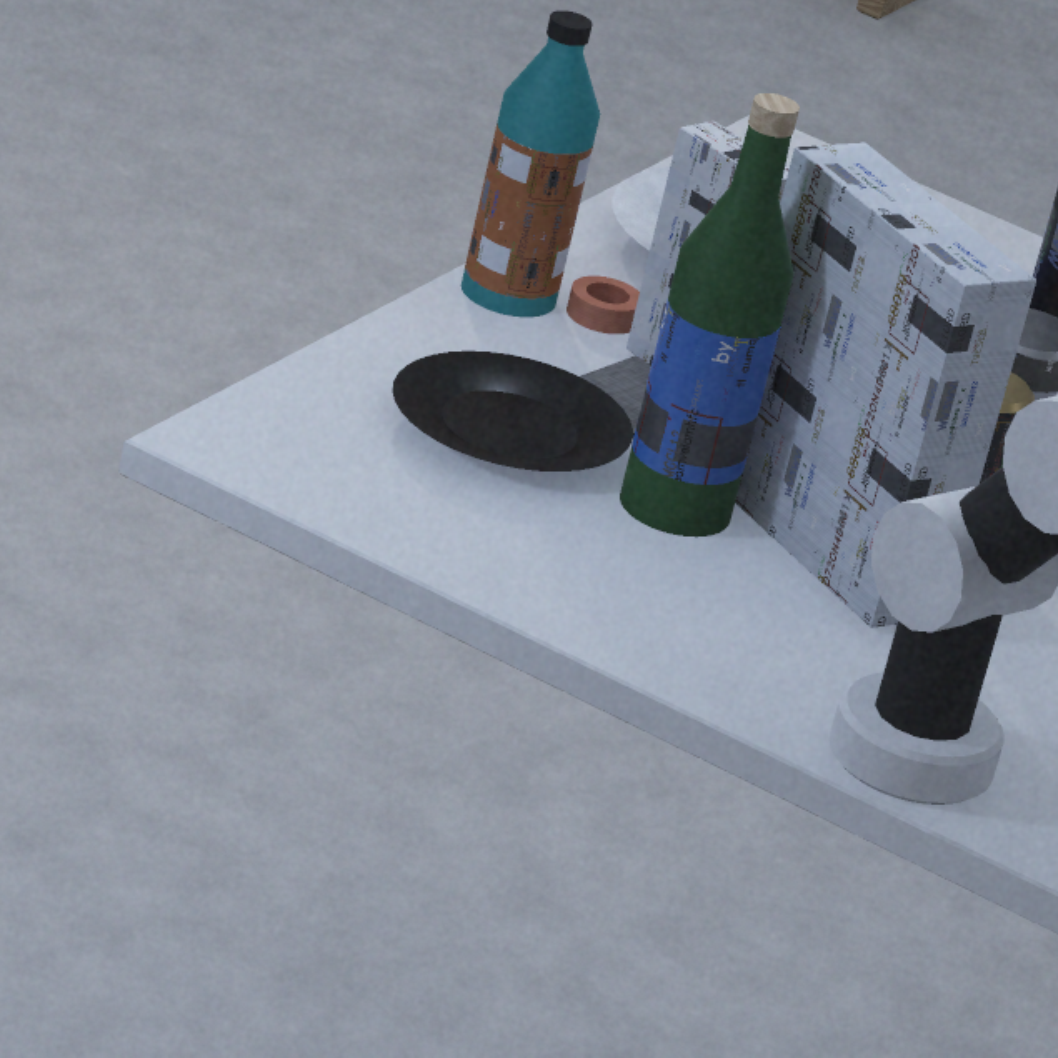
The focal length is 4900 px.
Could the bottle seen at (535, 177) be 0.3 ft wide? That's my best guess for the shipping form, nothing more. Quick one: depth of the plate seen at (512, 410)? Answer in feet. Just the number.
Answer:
10.9
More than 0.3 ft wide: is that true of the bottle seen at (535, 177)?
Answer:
no
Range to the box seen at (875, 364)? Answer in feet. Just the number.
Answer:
10.3
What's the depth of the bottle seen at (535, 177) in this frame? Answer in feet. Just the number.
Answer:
11.2
